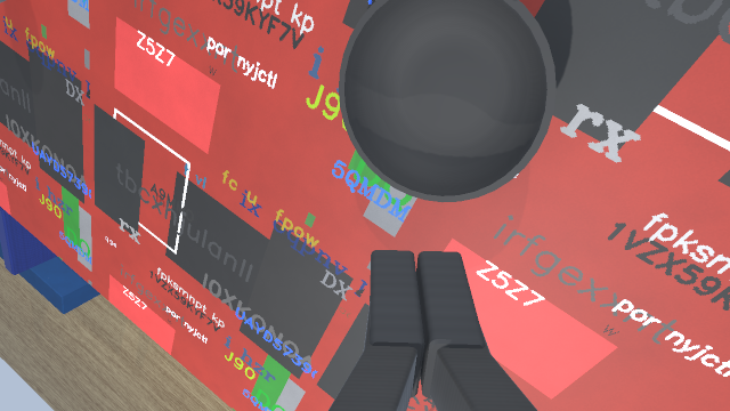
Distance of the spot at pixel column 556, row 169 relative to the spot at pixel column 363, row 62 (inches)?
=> My estimate is 3.9 in.
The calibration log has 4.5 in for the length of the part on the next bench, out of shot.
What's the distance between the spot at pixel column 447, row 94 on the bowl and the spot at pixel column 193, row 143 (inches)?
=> ~7.3 in
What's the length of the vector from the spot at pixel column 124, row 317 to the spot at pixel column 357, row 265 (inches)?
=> The distance is about 100.5 in.
